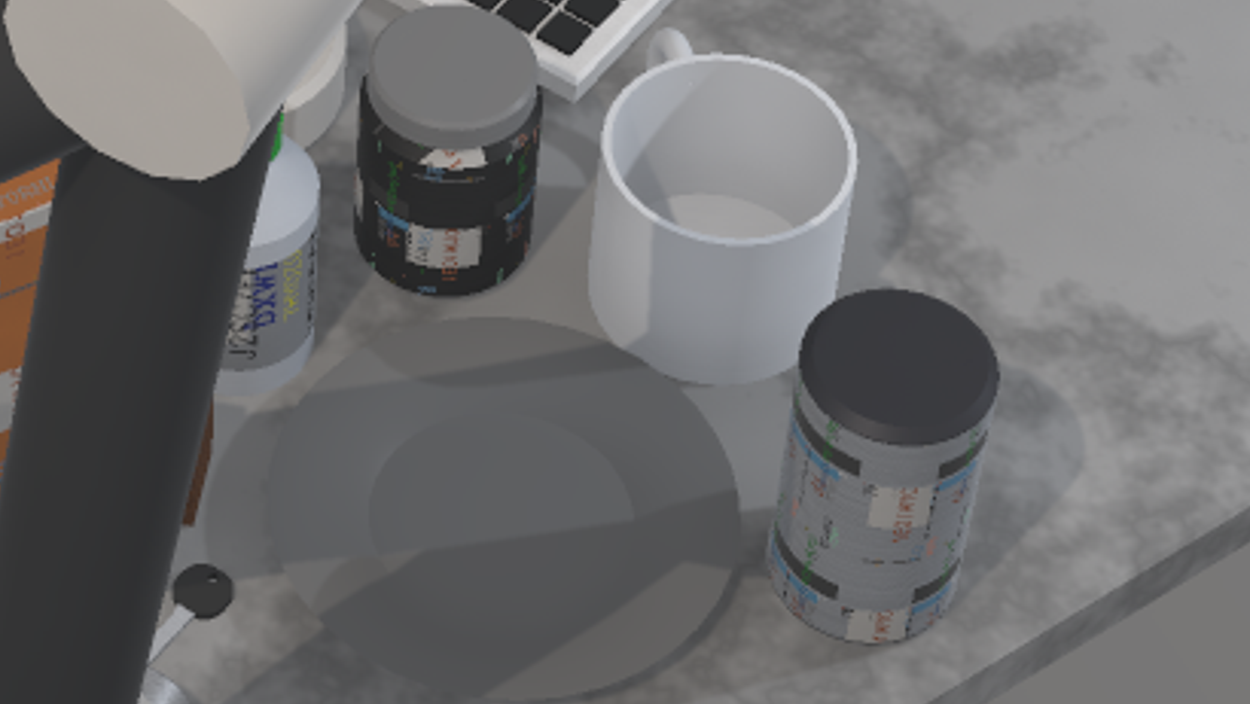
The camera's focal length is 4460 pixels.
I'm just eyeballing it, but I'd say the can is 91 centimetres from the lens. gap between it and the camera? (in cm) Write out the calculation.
Physical span ≈ 6.5 cm
Endpoints: (783, 447), (978, 485)
Span in the image = sqrt((978 - 783)^2 + (485 - 447)^2) = 199 px
Depth = focal length * physical span / span in the image = 4460 * 6.5 / 199 = 145.7 cm
